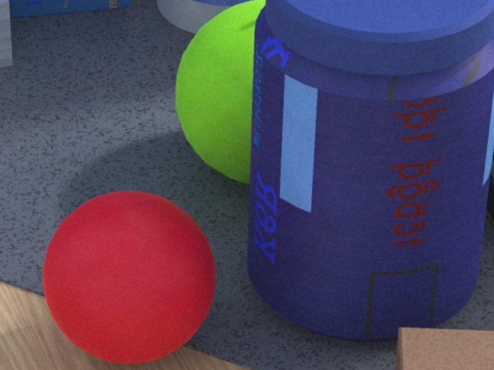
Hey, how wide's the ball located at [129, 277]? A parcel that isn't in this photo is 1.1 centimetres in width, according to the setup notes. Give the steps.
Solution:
Distance ≈ 64.7 cm
Opposite edges: (42, 277), (214, 277)
Apparent span = 214 - 42 = 172 px
Focal length ≈ 2070 px
Physical span = distance × apparent span / focal length = 64.7 × 172 / 2070 = 5.4 cm
